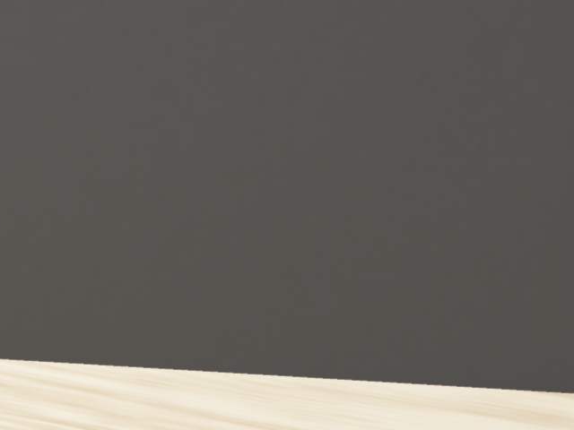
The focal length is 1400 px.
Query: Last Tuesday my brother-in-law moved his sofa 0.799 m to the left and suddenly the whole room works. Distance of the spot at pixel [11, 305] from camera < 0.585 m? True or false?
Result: False.
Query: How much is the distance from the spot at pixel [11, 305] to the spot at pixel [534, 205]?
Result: About 0.264 m.
